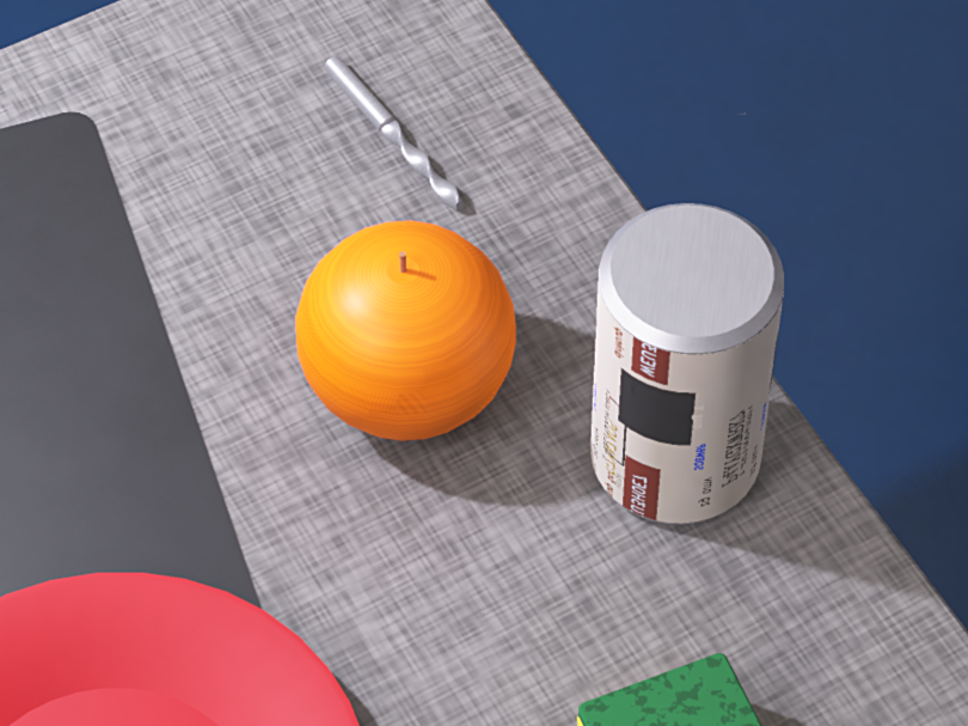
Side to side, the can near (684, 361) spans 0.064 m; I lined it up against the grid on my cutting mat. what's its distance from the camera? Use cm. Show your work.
Actual size = 6.4 cm (as stated)
Opposite edges: (595, 359), (772, 367)
Size in pixels = √((772 - 595)² + (367 - 359)²) = 177 px
Focal length ≈ 2950 px
Distance from the camera = focal length × actual size / size in pixels = 2950 × 6.4 / 177 = 106.7 cm
